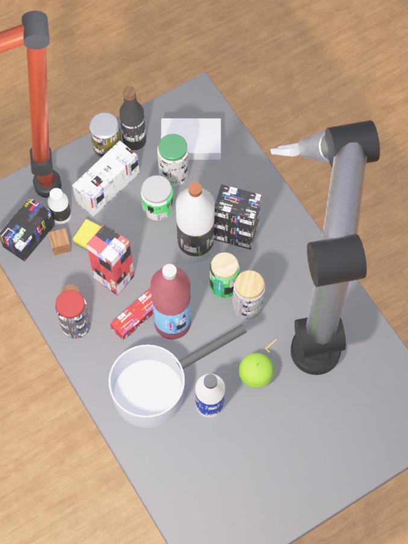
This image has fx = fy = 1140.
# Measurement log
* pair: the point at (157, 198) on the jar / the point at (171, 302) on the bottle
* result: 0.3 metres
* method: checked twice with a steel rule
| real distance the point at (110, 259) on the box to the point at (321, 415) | 0.5 metres |
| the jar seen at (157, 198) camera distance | 2.3 metres |
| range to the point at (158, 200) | 2.3 metres |
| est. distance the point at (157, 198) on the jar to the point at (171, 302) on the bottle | 0.3 metres |
